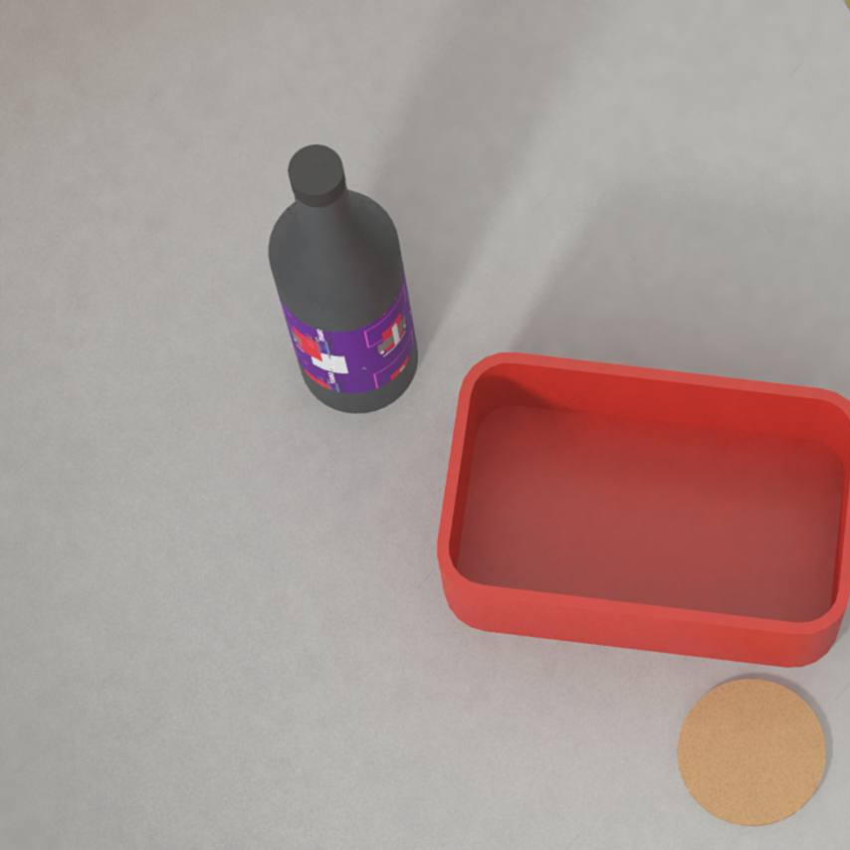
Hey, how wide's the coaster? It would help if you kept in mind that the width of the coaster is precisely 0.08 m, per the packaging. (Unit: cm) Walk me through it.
Real span ≈ 8.0 cm (your figure)
No estimate is needed, so the answer is 8.0 cm.
